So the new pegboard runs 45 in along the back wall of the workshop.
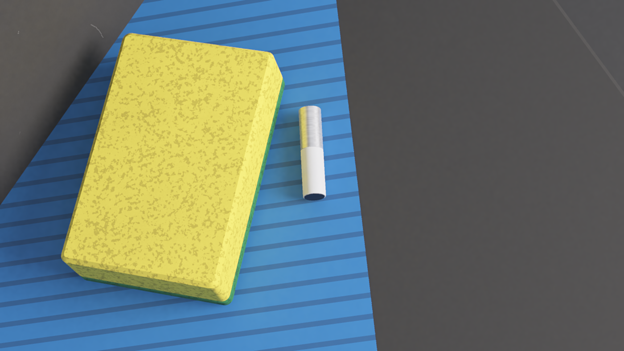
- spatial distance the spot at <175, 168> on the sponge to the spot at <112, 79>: 2 in.
